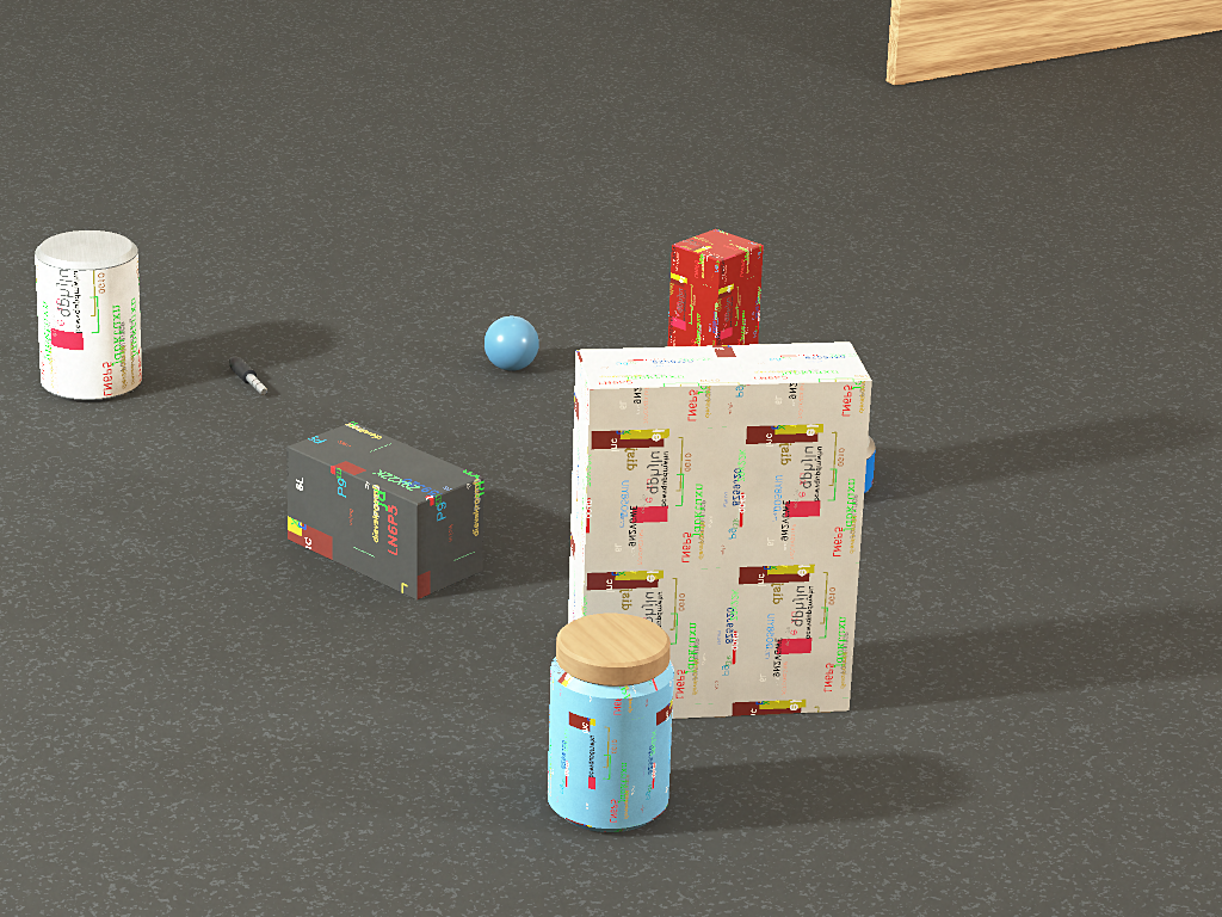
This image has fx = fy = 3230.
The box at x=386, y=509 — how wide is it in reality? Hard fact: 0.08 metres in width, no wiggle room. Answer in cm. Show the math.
Actual size = 8.0 cm (from the question)
No estimate is needed, so the answer is 8.0 cm.
